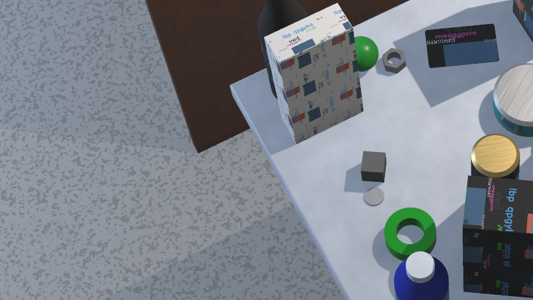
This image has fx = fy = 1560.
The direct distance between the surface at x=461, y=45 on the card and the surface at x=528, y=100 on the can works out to 13 centimeters.
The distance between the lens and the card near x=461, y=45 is 191 centimeters.
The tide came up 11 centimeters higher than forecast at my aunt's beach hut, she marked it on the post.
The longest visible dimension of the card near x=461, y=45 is 9 centimeters.
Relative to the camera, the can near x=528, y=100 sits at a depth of 183 centimeters.
